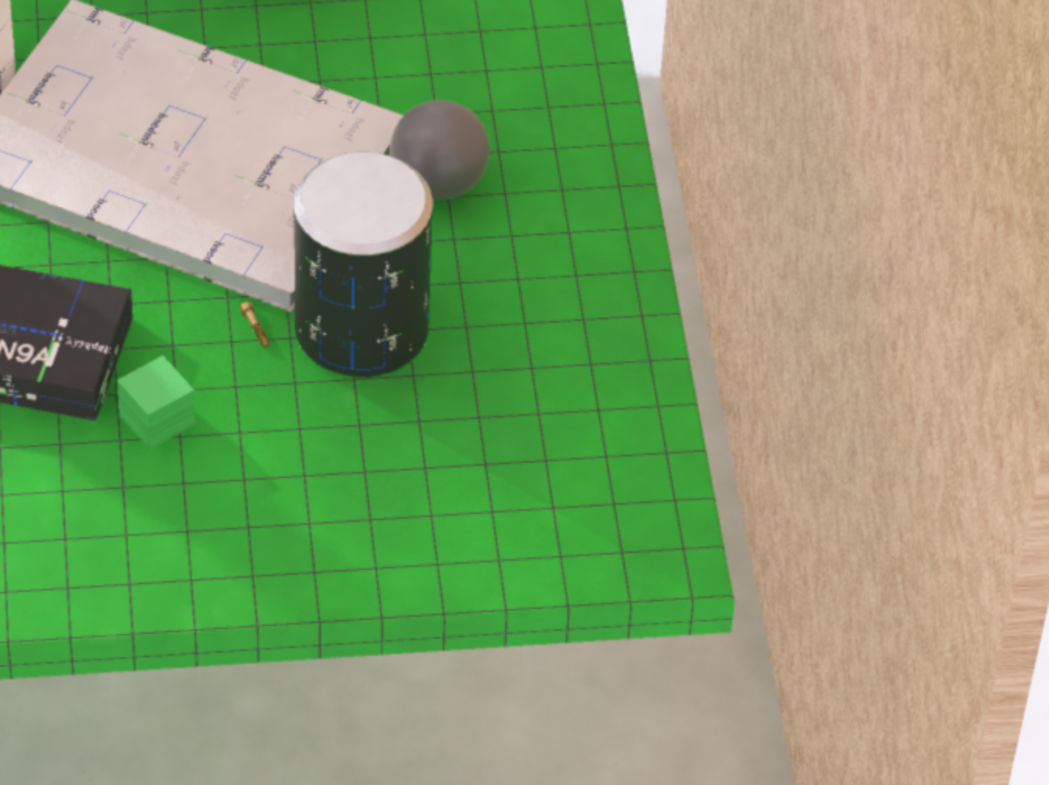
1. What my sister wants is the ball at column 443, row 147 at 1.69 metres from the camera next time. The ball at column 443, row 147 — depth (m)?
2.3
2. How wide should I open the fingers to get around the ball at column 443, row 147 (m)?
0.06
